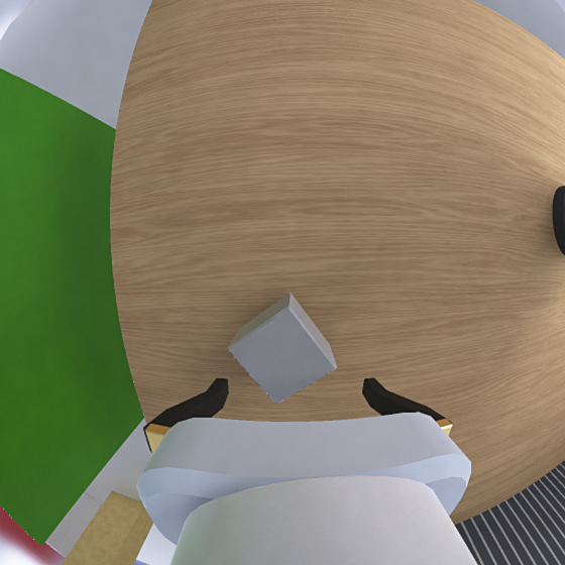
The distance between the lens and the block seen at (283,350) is 15 centimetres.
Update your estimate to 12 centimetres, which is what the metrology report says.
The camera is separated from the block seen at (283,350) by 12 centimetres.
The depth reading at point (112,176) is 14 centimetres.
